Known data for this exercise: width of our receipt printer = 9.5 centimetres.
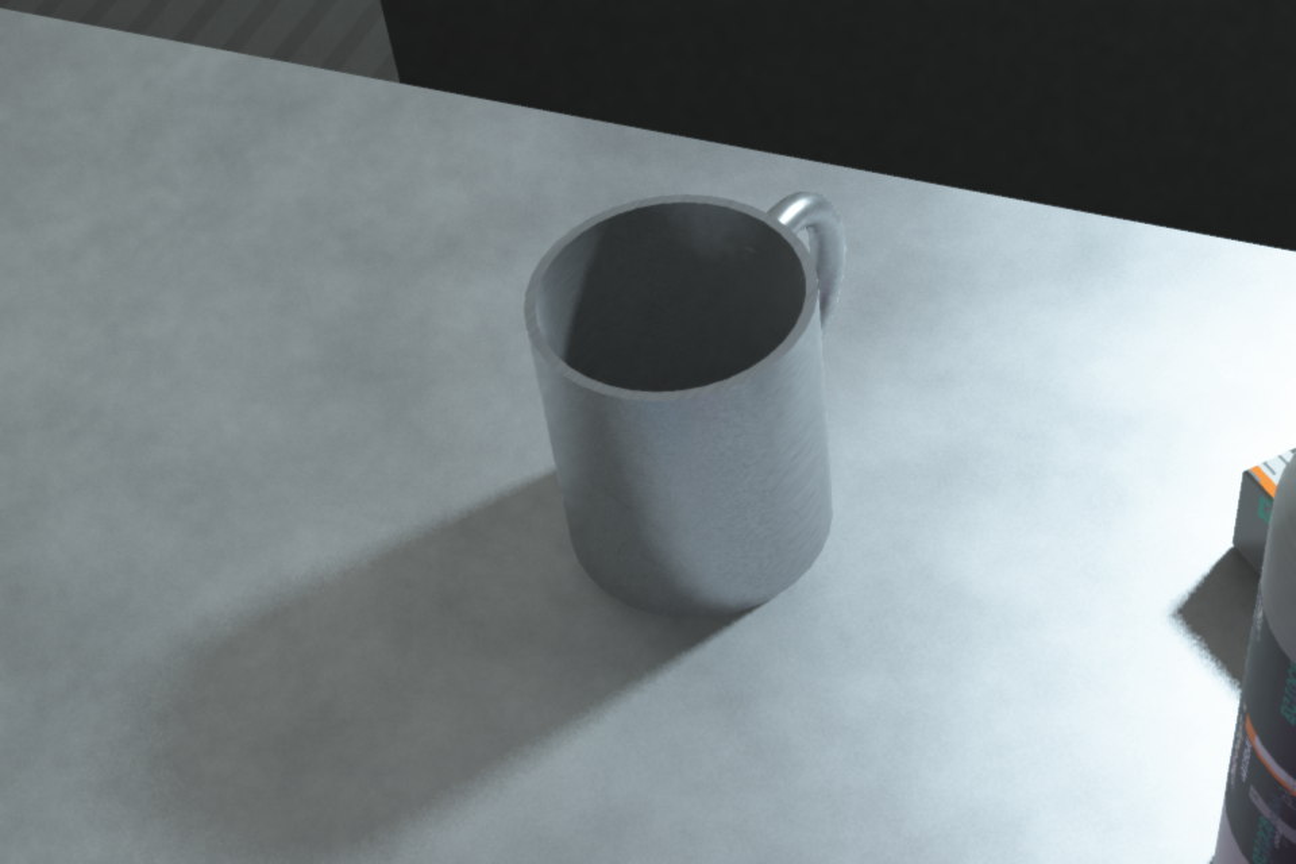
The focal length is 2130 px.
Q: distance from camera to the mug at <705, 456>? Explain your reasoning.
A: True size ≈ 7.3 cm
Edge pixels: (543, 405), (825, 405)
Size in the image = 825 - 543 = 282 px
Distance = focal length · true size / size in the image = 2130 · 7.3 / 282 = 55.1 cm
